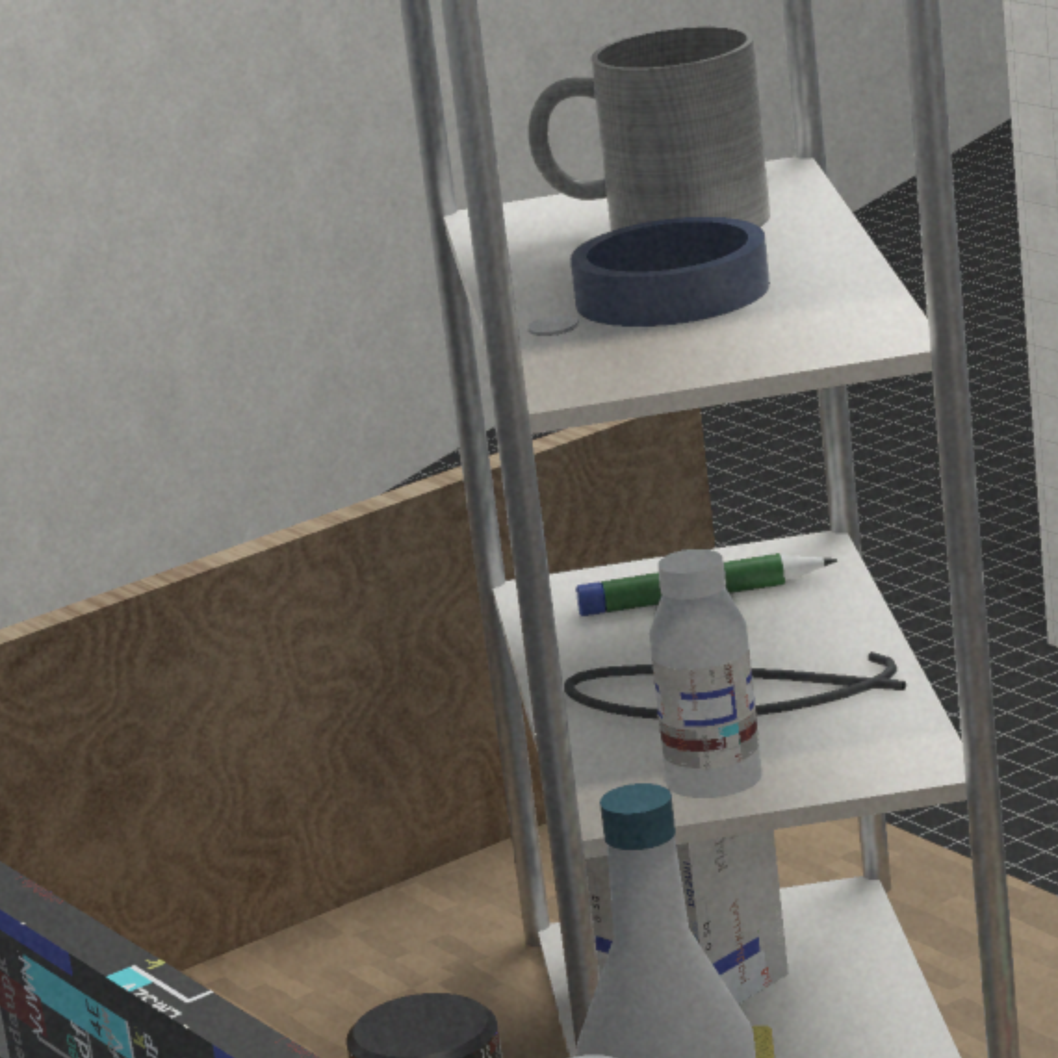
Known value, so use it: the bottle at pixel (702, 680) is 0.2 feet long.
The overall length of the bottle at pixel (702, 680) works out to 0.2 feet.
